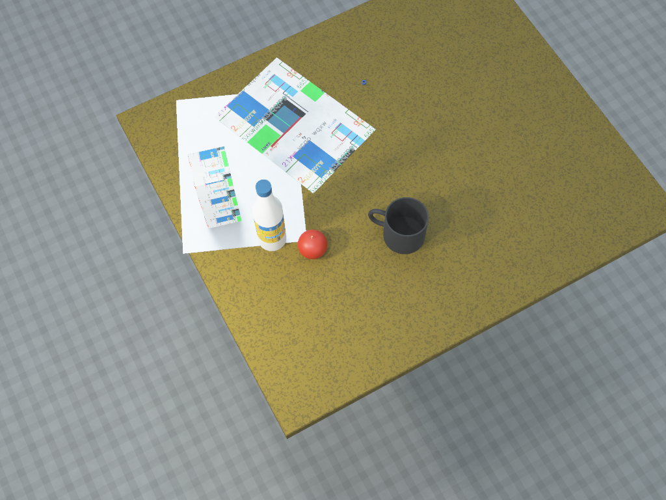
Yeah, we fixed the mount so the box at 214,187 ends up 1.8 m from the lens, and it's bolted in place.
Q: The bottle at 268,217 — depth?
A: 1.8 m
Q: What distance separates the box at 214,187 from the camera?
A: 1.8 m
